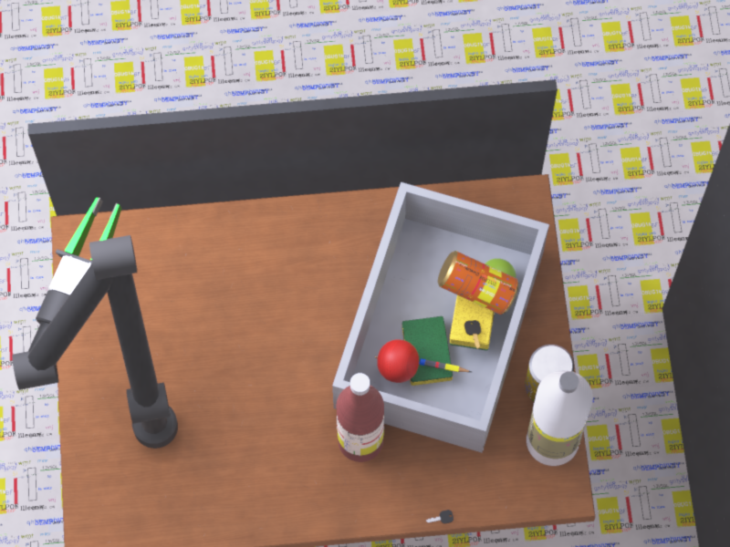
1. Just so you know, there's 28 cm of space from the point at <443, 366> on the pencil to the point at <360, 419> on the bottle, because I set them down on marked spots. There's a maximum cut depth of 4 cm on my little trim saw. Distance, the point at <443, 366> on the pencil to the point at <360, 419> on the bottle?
28 cm
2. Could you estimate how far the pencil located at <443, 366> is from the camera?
384 cm
